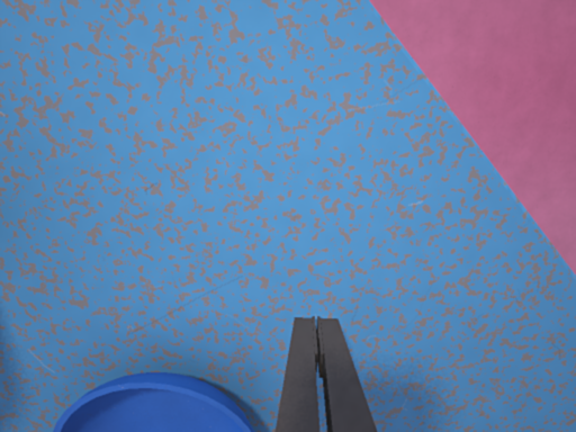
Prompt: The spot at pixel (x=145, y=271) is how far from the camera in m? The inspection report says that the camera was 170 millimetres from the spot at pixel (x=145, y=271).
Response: 0.17 m

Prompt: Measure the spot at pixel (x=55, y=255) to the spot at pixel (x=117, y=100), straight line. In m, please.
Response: 0.084 m

